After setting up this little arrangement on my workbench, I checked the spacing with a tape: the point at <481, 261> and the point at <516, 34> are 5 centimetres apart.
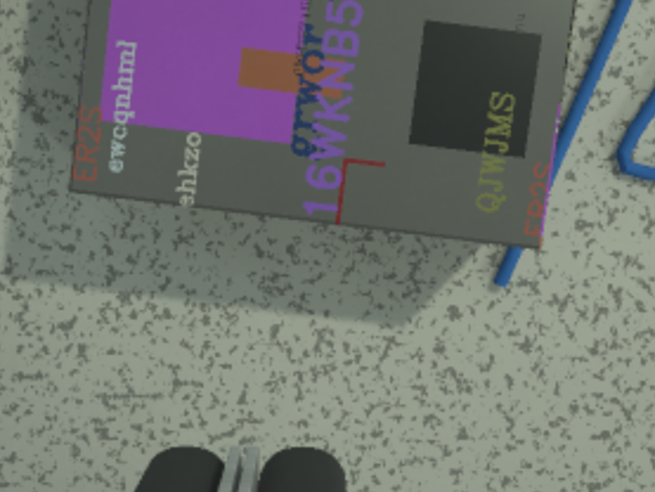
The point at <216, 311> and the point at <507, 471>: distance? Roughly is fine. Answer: I get 7 centimetres.
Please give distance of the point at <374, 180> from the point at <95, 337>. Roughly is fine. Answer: It comes to 7 centimetres.
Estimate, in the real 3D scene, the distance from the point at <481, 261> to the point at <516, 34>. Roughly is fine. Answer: 5 centimetres
